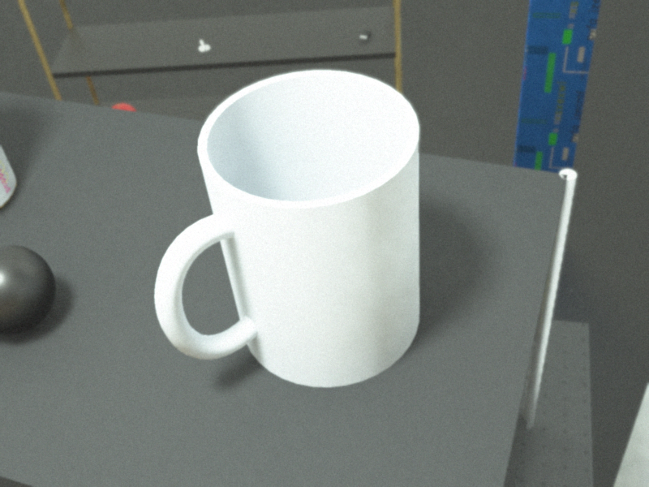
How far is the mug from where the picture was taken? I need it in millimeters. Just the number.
297
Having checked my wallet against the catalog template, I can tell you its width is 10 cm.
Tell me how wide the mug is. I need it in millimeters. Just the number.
88
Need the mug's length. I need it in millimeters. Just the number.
134
